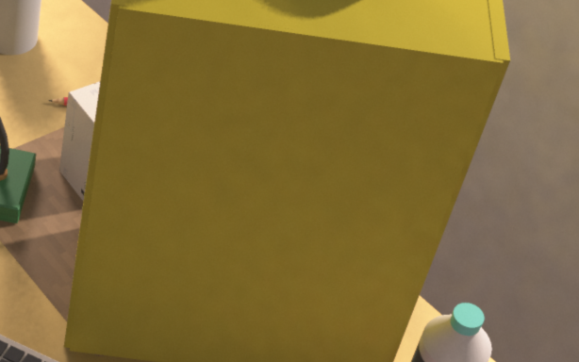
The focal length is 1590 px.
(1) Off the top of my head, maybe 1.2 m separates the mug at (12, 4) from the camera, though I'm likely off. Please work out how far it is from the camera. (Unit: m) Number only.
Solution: 1.82
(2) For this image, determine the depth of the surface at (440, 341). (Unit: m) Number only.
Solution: 1.55
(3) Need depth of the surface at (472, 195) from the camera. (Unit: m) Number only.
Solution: 2.14
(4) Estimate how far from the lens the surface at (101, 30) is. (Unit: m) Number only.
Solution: 1.94
